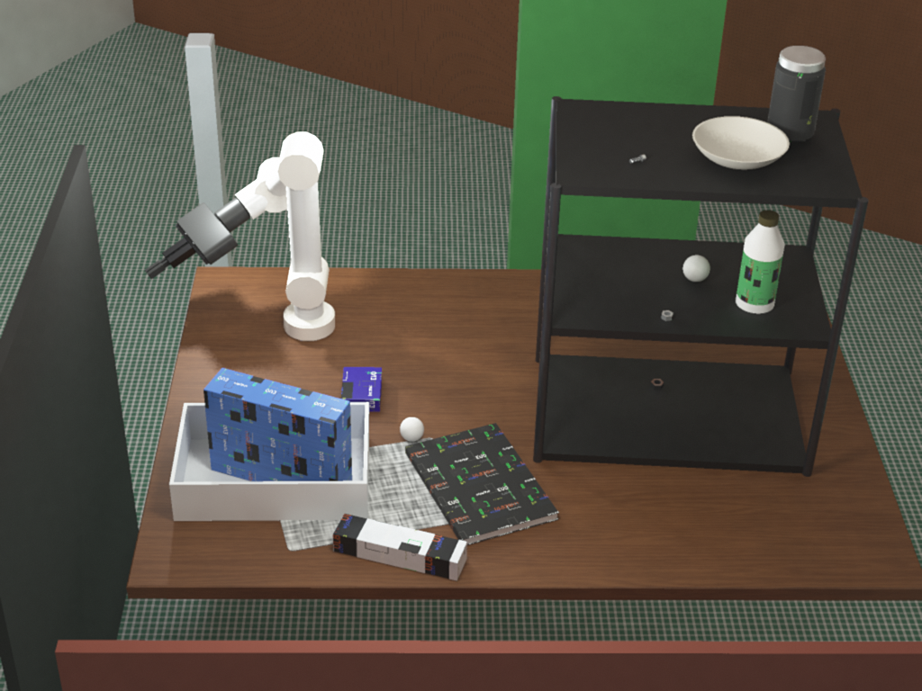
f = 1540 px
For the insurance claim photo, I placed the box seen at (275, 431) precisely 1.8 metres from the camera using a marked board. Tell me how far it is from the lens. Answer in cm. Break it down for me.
Depth = 180.0 cm (as stated)
Answer: 180.0 cm
